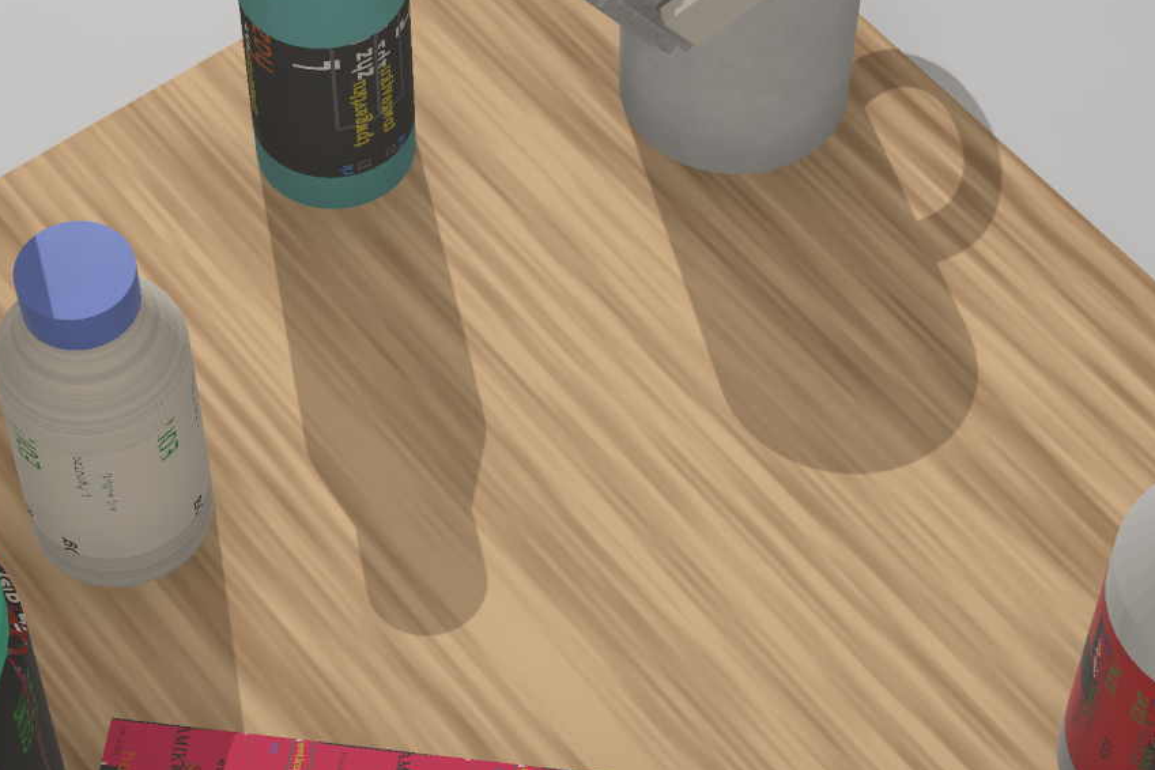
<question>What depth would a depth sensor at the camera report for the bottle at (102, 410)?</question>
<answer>76.9 cm</answer>
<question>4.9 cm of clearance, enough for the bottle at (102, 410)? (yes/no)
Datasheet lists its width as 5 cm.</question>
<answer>no</answer>
